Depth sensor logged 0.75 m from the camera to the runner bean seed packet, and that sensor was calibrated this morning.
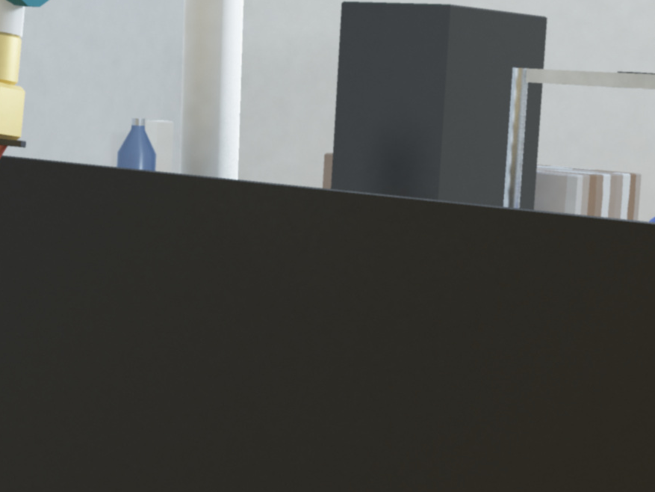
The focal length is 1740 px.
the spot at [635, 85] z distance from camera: 2.04 m
